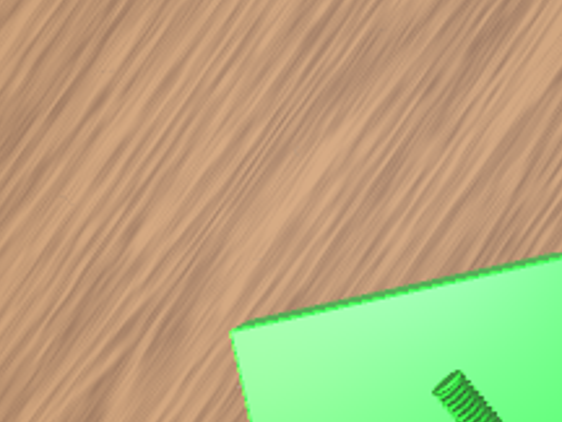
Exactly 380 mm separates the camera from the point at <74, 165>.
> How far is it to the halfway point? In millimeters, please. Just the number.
190
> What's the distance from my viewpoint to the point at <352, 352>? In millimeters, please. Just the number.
299
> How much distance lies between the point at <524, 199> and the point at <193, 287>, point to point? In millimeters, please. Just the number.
168
